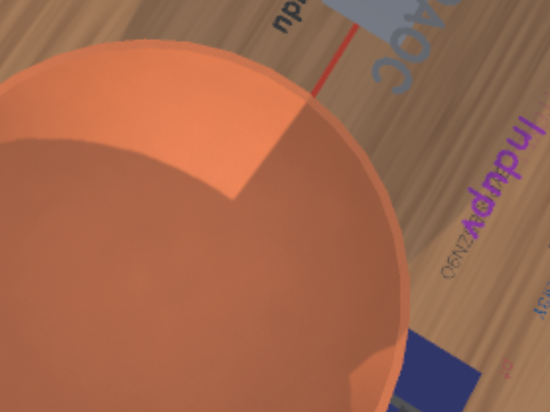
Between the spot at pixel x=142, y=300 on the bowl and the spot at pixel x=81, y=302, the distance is 23 millimeters.
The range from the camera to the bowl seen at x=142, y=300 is 259 millimeters.
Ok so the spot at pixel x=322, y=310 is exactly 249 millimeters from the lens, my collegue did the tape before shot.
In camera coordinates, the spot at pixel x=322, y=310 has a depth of 249 millimeters.
